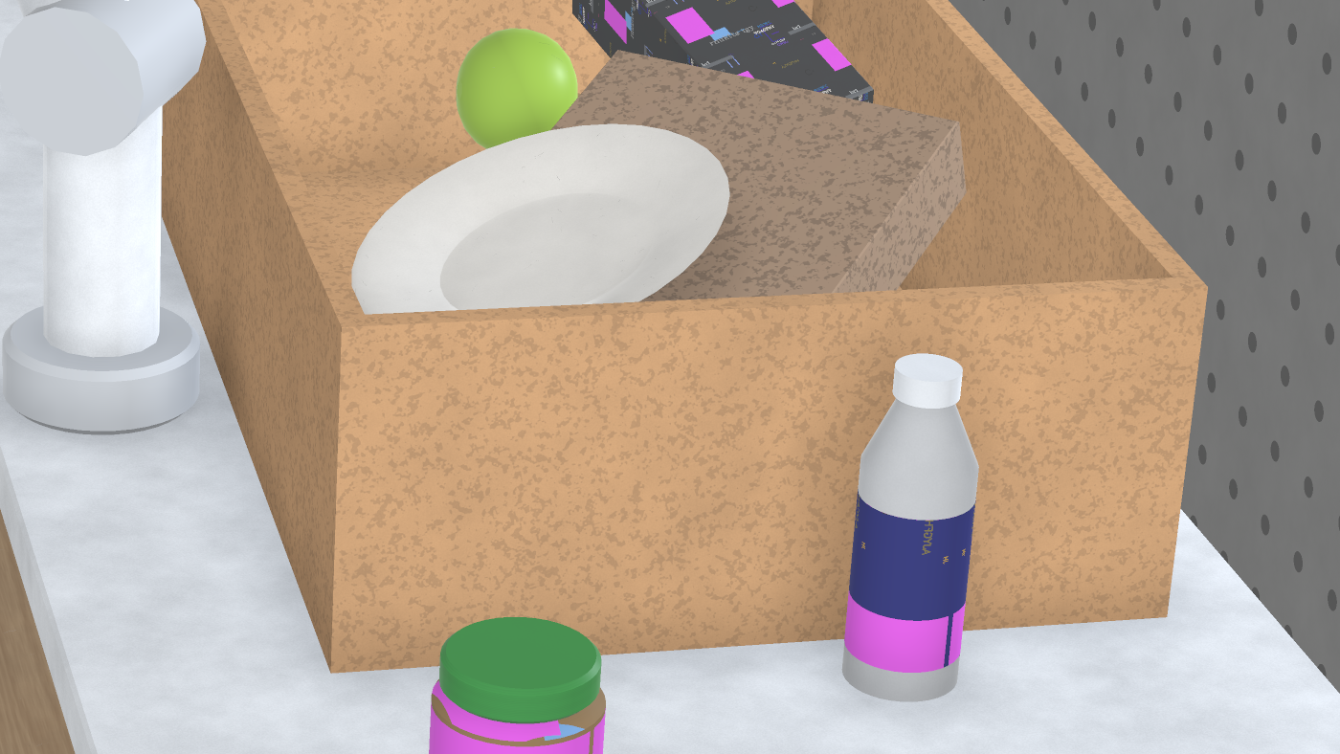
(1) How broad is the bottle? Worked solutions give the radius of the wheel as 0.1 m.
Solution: Approximately 0.05 m.
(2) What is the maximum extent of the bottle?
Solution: Approximately 0.16 m.
